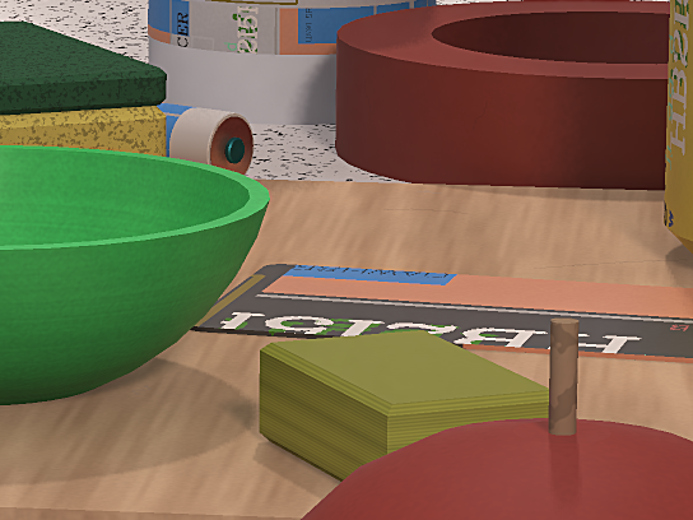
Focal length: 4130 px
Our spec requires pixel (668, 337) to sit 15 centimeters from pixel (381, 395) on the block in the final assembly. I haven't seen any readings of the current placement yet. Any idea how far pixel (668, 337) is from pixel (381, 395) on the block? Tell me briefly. The distance is about 11.4 centimeters.
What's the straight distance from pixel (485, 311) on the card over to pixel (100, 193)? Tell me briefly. Close to 6.7 centimeters.
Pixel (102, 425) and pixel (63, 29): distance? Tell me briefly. About 42.9 centimeters.
